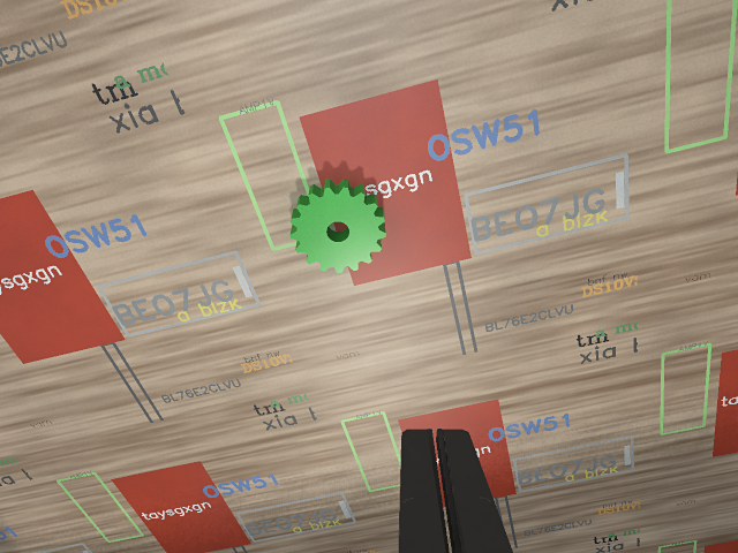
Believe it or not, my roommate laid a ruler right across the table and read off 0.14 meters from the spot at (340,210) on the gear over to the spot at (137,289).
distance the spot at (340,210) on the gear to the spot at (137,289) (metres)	0.14
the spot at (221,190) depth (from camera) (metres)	0.31
